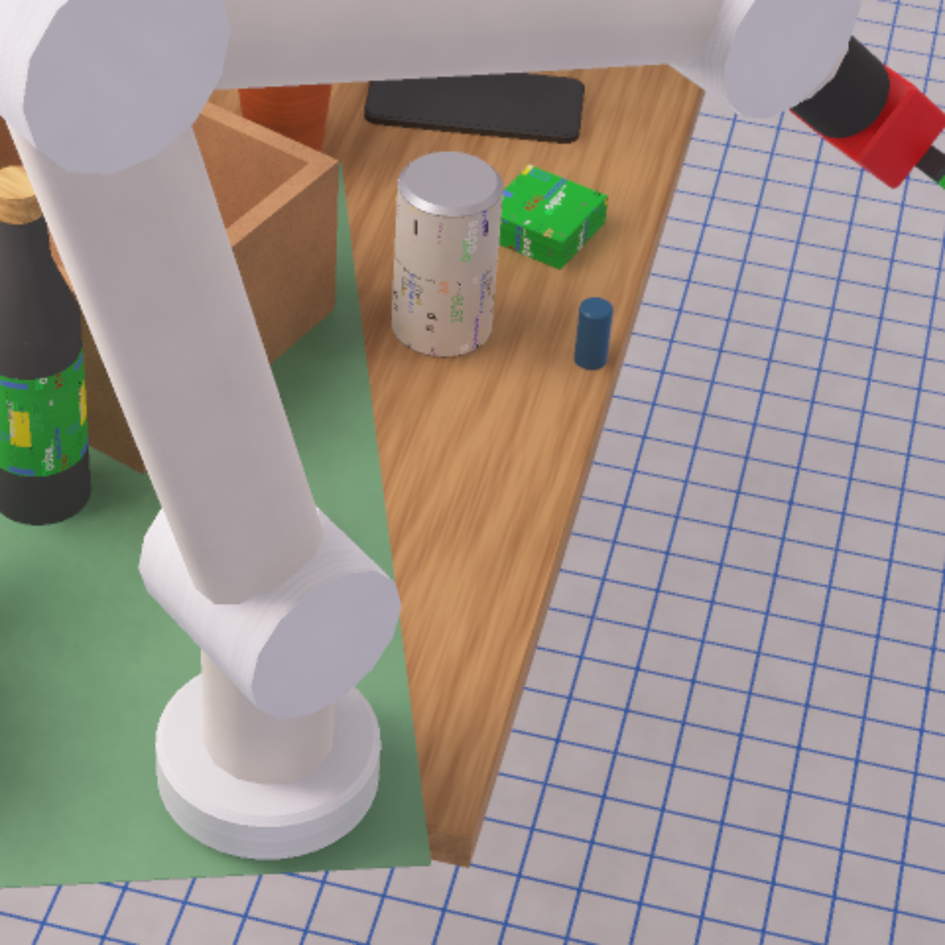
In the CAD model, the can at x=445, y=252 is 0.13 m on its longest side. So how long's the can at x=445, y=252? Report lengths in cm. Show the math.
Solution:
True size = 13.0 cm (given)
Answer: 13.0 cm
